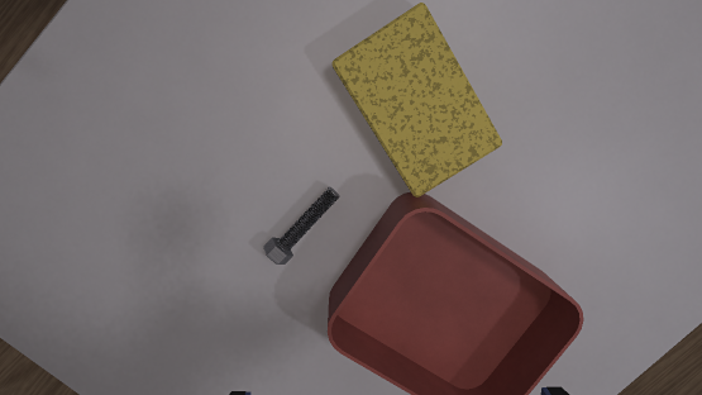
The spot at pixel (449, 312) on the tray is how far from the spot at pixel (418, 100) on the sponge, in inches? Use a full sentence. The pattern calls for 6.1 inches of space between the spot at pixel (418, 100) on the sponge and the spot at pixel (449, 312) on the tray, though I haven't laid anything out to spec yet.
The 3D distance between the spot at pixel (418, 100) on the sponge and the spot at pixel (449, 312) on the tray comes to 6.8 inches.
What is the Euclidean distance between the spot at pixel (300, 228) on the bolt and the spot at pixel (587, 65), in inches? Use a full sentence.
The vector from the spot at pixel (300, 228) on the bolt to the spot at pixel (587, 65) has a length of 9.6 inches.
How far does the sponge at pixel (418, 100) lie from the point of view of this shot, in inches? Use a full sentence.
The range from the camera to the sponge at pixel (418, 100) is 12.3 inches.
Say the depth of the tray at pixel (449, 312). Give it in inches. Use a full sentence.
The z-distance from the camera to the tray at pixel (449, 312) is 14.7 inches.
